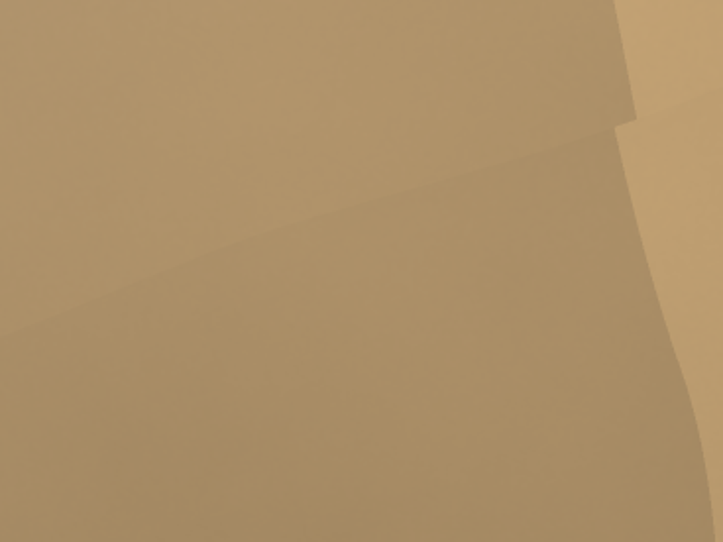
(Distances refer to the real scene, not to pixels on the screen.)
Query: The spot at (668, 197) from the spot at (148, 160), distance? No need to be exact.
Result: 5 cm
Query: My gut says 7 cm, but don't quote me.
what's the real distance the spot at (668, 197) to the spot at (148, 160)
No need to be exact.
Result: 5 cm
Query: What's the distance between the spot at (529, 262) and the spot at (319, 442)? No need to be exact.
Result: 3 cm
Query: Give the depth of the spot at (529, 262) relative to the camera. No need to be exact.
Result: 10 cm
